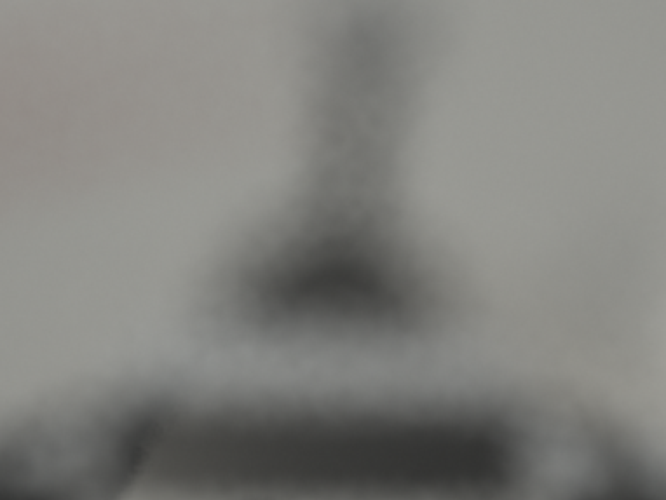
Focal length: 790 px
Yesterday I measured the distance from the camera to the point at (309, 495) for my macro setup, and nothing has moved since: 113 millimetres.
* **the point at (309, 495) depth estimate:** 113 millimetres.
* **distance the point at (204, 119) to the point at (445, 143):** 30 millimetres.
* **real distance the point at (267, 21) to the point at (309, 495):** 65 millimetres.
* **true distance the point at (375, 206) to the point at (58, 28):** 45 millimetres.
